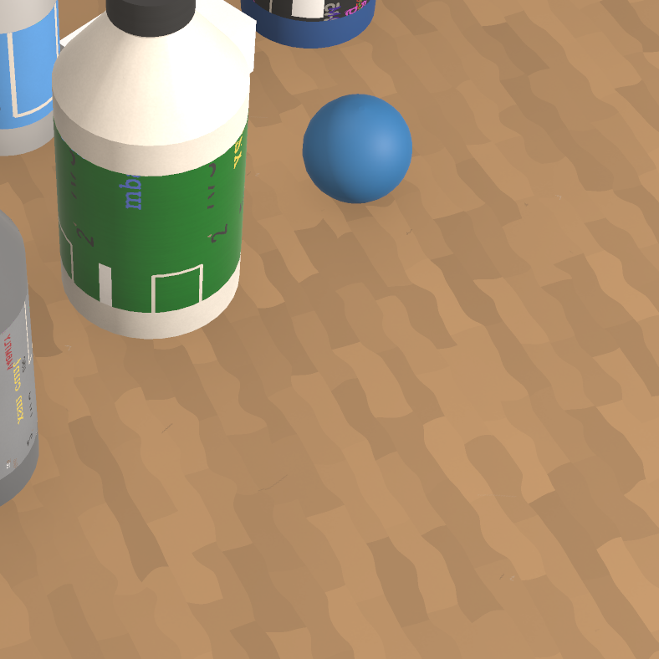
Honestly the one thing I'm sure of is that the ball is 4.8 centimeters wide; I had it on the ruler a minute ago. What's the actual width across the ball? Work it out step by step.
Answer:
Real size = 4.8 cm (as stated)
There's nothing to calculate: the width is 4.8 cm.
